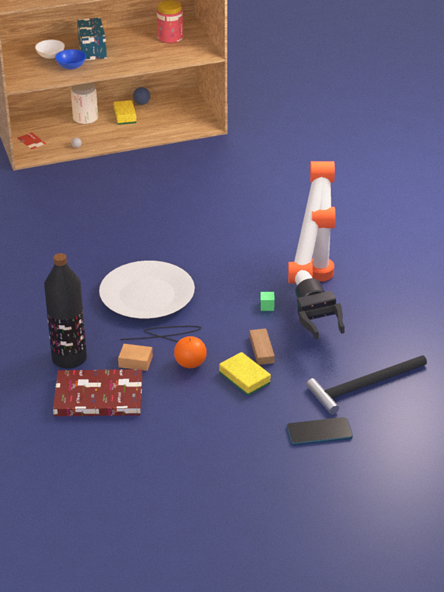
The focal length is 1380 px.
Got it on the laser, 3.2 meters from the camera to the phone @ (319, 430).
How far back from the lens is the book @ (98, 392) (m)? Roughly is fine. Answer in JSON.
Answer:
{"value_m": 3.3}
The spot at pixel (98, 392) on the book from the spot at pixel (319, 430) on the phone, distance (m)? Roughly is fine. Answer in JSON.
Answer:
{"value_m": 0.5}
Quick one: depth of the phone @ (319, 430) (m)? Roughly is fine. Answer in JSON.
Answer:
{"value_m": 3.2}
